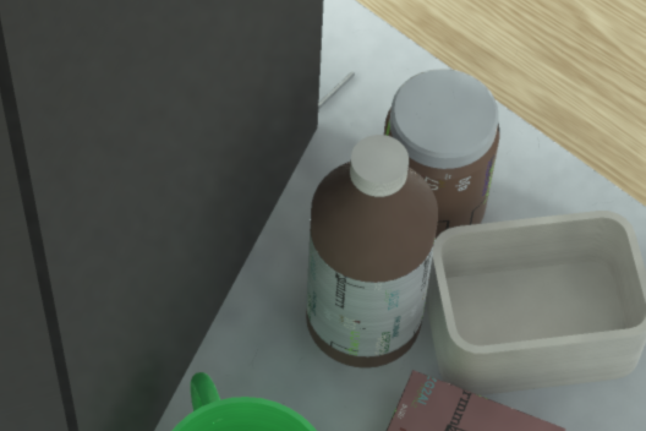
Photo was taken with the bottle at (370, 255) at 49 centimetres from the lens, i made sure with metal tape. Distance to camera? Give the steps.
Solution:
Distance from the camera = 49.0 cm (from the question)
There's nothing to calculate: the depth is 49.0 cm.
